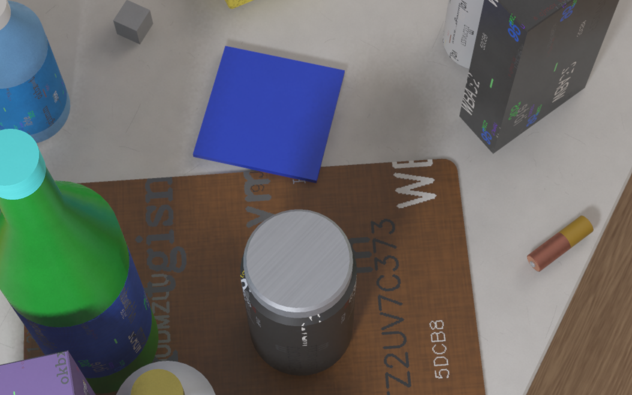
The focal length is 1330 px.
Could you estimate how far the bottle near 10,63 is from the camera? around 874 mm
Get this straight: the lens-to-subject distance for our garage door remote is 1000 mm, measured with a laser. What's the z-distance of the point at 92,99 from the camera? around 987 mm
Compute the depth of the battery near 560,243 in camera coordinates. around 926 mm
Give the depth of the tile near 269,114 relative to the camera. around 973 mm
